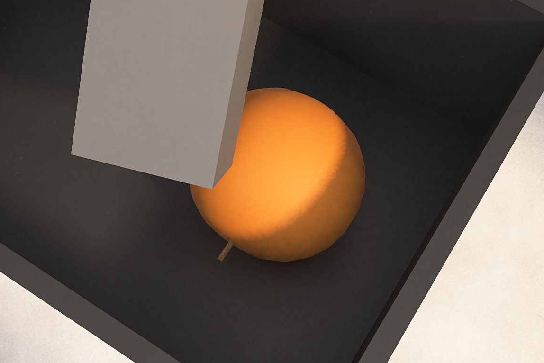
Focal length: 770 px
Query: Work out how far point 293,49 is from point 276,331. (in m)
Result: Roughly 0.155 m in a straight line.
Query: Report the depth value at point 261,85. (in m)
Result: 0.417 m or so.
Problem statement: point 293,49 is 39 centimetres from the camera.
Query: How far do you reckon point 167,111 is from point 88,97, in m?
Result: Straight line: 0.028 m.
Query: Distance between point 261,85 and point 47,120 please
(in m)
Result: I get 0.107 m.
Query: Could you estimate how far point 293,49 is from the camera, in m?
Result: Depth: 0.39 m.
